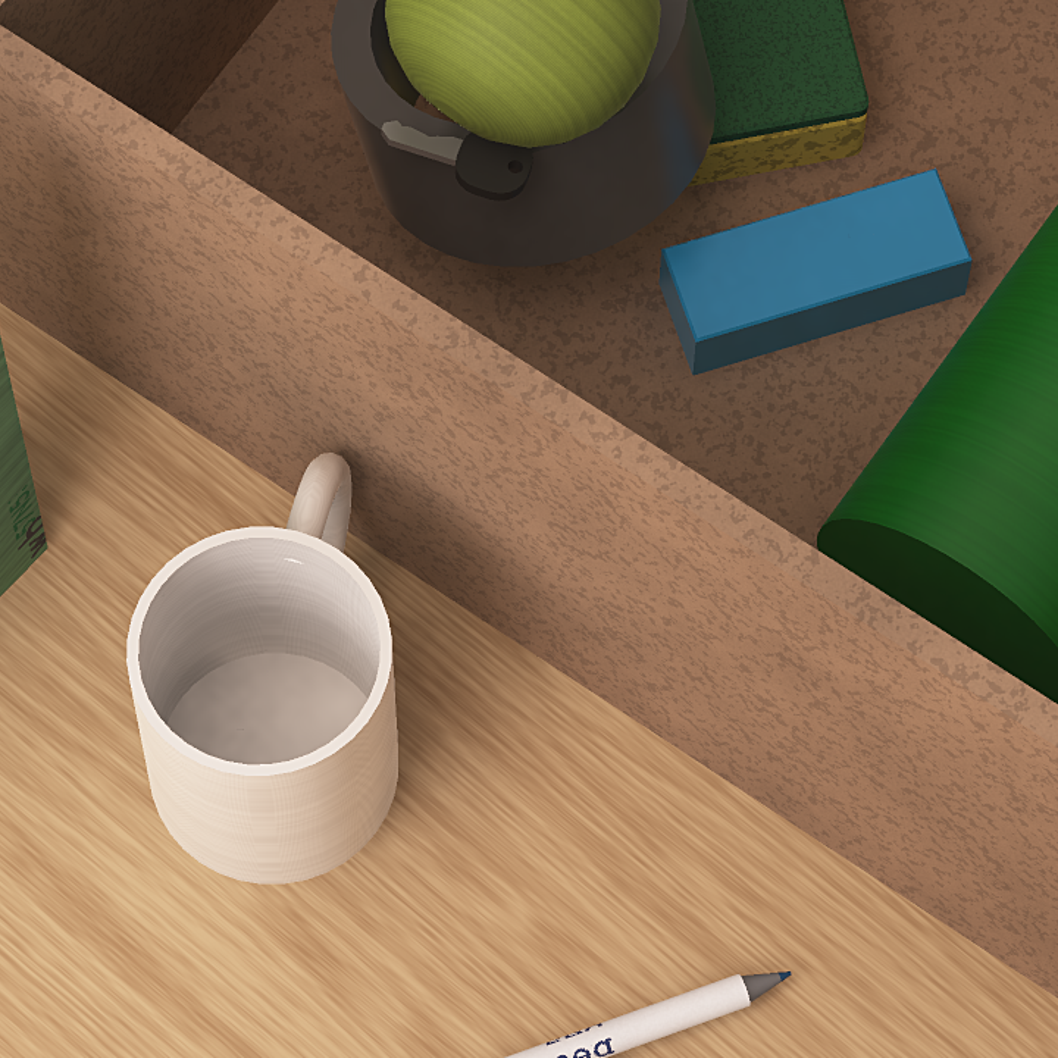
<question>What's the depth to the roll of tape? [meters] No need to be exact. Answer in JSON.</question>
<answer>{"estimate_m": 1.4}</answer>
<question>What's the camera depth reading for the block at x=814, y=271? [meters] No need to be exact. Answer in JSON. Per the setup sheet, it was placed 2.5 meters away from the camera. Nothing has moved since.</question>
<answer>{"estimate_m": 2.5}</answer>
